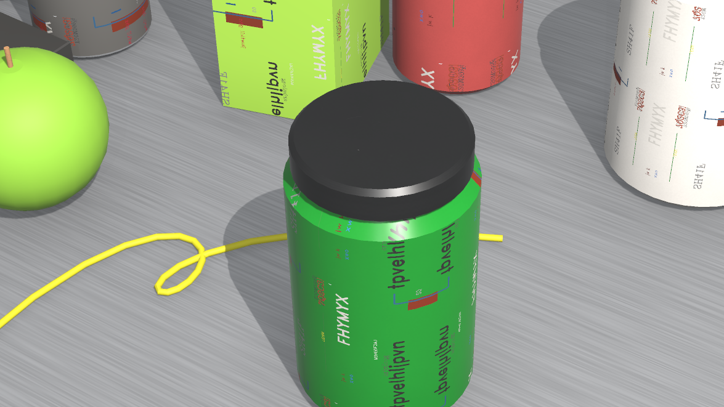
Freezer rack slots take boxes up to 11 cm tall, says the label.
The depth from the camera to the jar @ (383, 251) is 50 cm.
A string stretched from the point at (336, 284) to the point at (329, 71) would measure 21 cm.
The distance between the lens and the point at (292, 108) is 72 cm.
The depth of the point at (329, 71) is 70 cm.
